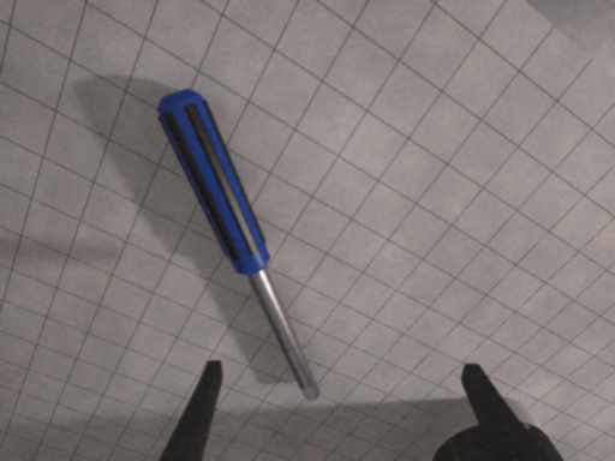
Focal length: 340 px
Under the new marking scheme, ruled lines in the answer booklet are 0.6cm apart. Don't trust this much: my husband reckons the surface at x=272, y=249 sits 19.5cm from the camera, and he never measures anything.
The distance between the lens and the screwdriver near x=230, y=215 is 12.7cm.
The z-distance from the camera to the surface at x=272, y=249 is 15.2cm.
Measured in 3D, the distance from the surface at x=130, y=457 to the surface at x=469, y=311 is 22.2cm.
